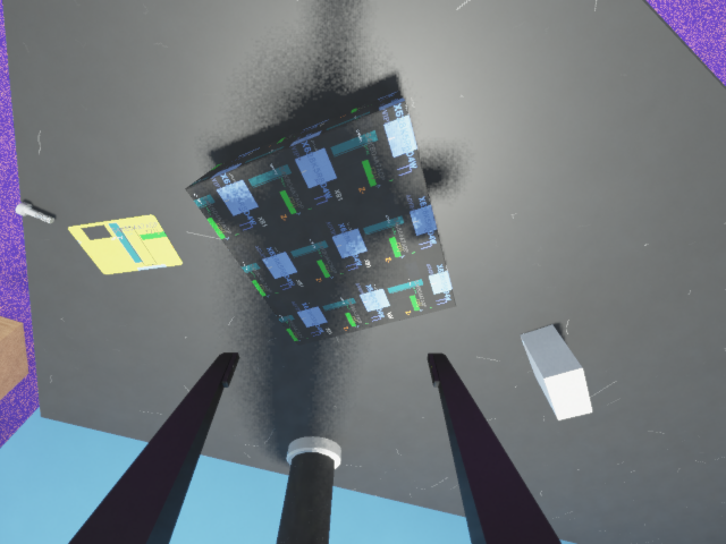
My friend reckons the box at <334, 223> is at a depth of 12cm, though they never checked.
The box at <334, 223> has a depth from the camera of 21cm.
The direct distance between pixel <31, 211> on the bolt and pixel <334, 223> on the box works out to 27cm.
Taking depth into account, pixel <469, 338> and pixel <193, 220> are 32cm apart.
